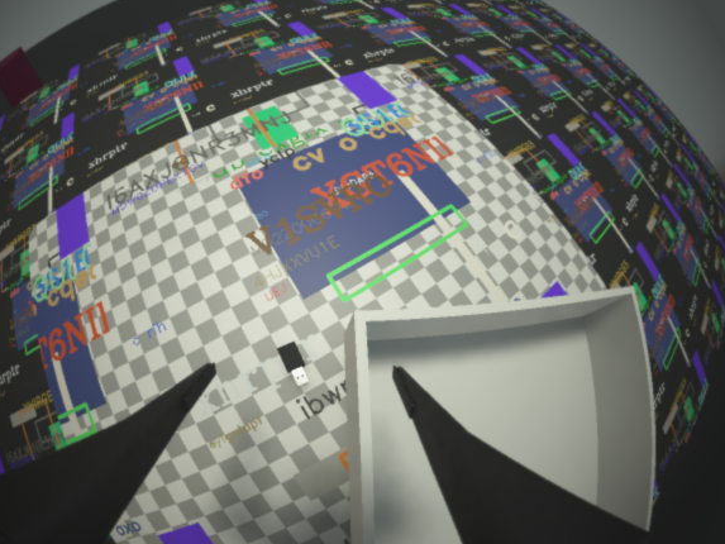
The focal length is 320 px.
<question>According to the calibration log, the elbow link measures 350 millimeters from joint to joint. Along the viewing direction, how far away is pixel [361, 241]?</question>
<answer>approx. 269 millimeters</answer>
